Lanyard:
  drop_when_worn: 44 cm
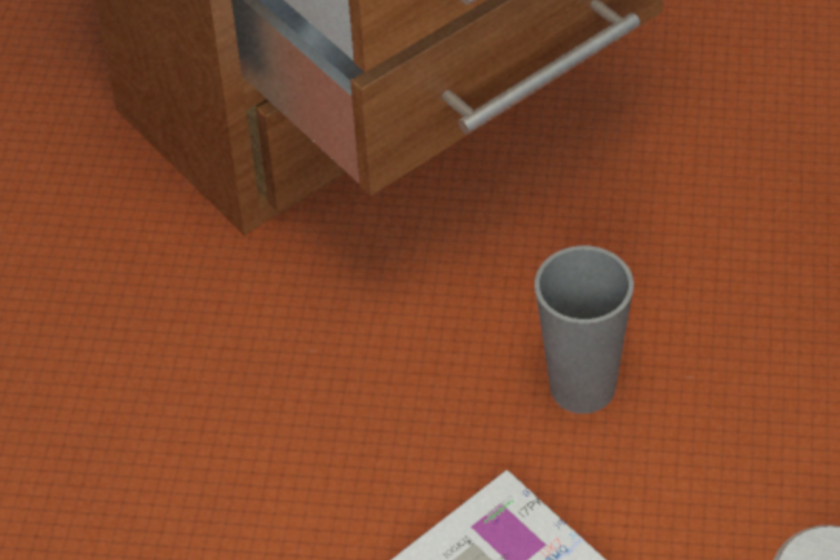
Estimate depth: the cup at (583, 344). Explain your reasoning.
Actual size ≈ 5.5 cm
Edges: (541, 329), (624, 329)
Size in pixels = 624 - 541 = 83 px
Focal length ≈ 2270 px
Distance from the camera = focal length * actual size / size in pixels = 2270 * 5.5 / 83 = 150.4 cm
